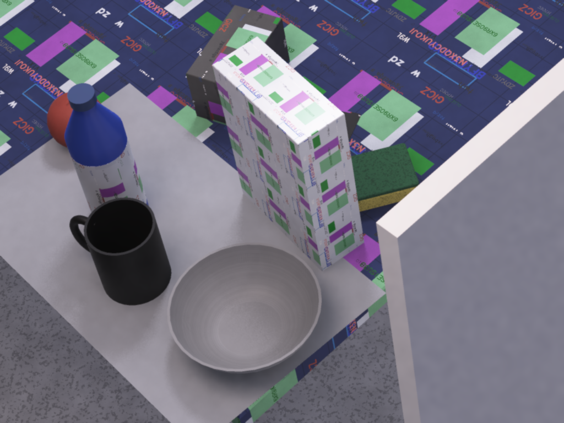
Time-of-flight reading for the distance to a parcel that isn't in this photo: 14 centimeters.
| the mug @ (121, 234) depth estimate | 184 centimeters |
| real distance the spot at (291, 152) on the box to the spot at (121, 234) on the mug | 27 centimeters |
